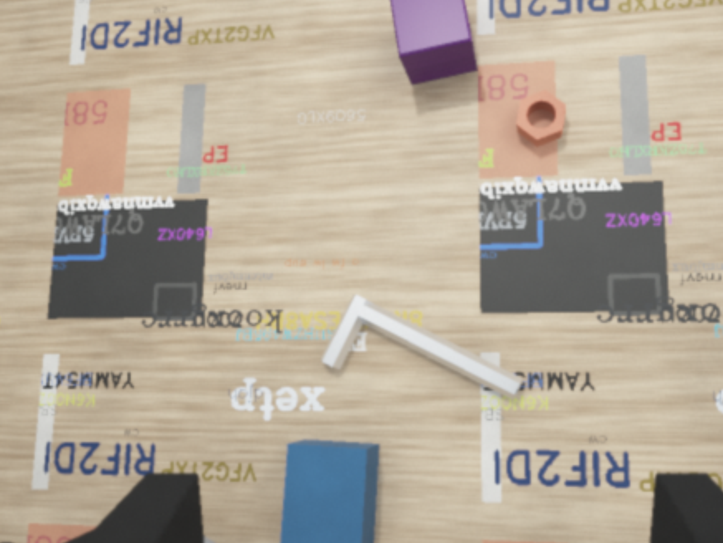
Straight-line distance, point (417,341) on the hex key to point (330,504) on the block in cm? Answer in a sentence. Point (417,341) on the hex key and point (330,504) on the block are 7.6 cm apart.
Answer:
The 3D distance between point (417,341) on the hex key and point (330,504) on the block comes to 7.6 cm.
